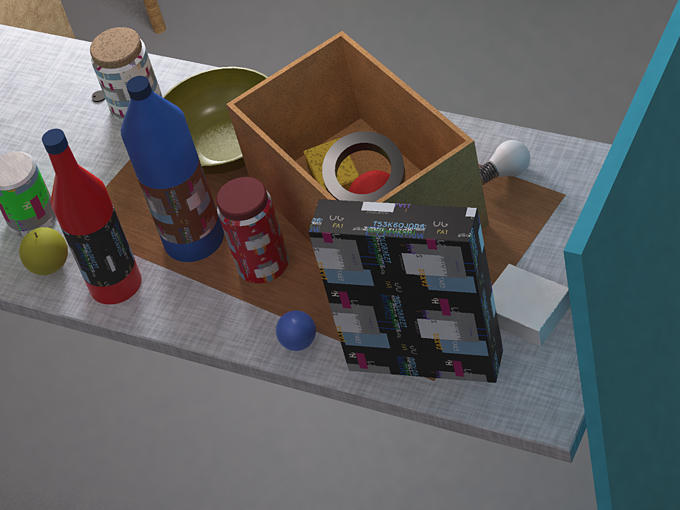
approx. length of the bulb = 7 centimetres
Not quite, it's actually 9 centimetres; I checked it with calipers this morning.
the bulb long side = 9 centimetres
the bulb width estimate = 5 centimetres
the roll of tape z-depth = 309 centimetres
